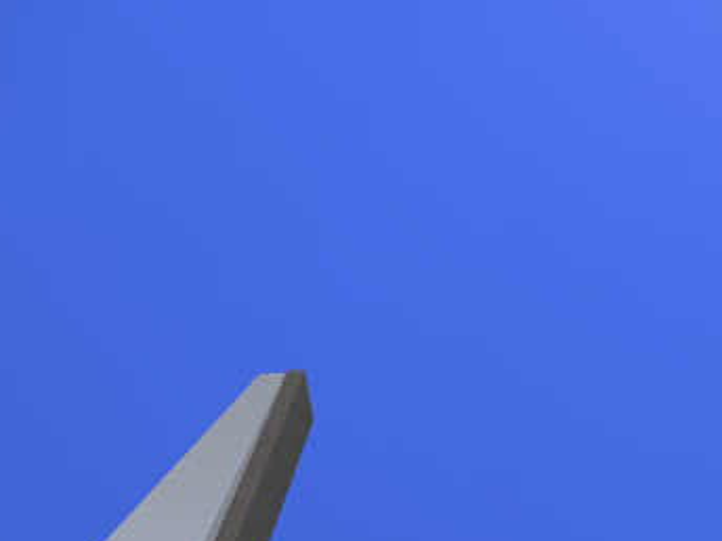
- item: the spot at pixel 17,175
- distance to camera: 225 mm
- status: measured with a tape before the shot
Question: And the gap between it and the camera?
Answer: 225 mm

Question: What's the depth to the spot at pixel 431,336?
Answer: Around 202 mm

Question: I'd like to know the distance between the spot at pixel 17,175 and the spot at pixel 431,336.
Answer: Around 98 mm

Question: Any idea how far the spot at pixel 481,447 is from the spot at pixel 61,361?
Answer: Around 99 mm

